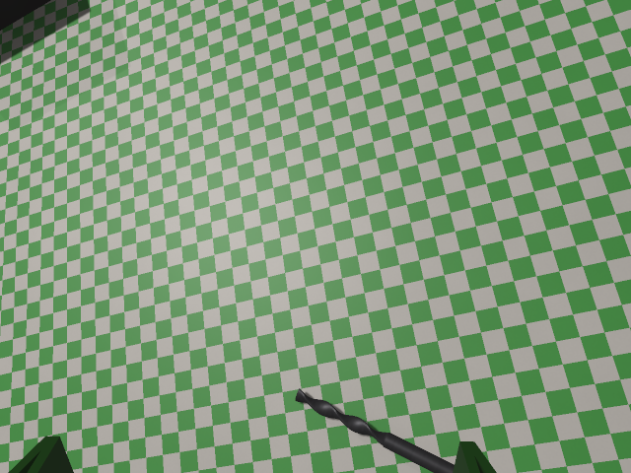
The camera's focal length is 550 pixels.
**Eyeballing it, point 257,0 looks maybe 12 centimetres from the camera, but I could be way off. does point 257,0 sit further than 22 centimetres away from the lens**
Yes.

